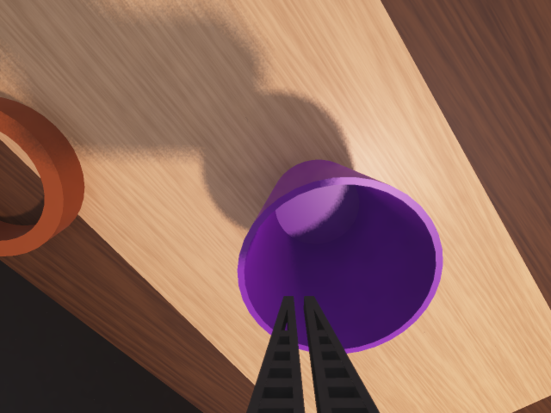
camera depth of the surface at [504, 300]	26 cm
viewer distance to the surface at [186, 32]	19 cm
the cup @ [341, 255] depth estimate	22 cm
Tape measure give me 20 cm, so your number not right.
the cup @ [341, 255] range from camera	20 cm
